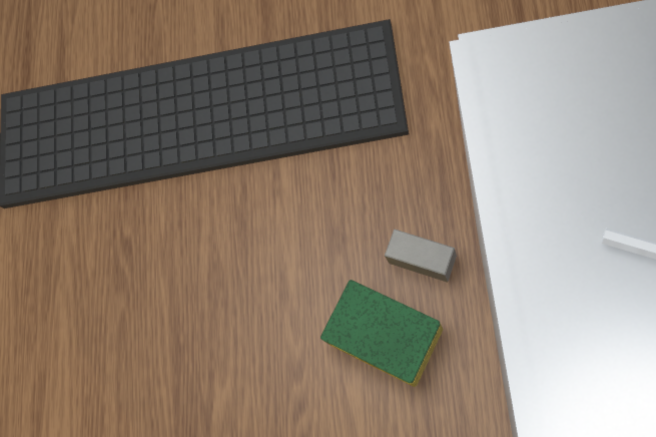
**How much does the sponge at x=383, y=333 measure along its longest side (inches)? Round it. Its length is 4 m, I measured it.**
That 4 m doesn't fit this picture. I'd estimate 4 in.

